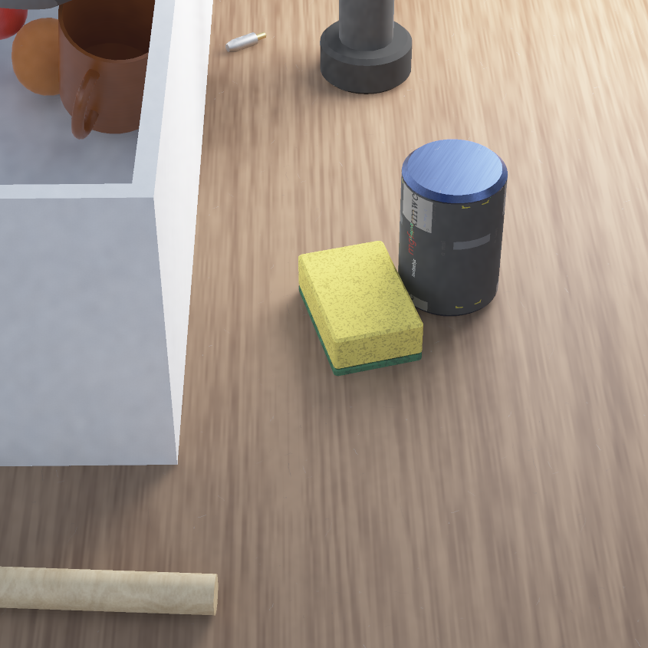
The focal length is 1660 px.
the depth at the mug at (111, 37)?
The camera is separated from the mug at (111, 37) by 137.8 cm.
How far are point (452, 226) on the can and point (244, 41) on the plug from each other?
Taking depth into account, point (452, 226) on the can and point (244, 41) on the plug are 40.4 cm apart.
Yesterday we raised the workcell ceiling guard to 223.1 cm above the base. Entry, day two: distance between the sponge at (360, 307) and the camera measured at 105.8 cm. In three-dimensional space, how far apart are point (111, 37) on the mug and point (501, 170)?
Measured point to point, point (111, 37) on the mug and point (501, 170) are 36.4 cm apart.
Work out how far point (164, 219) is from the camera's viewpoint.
Measured from the camera, point (164, 219) is 92.7 cm away.
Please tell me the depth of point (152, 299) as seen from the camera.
Point (152, 299) is at a depth of 91.1 cm.
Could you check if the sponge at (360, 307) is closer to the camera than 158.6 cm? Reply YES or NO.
YES.
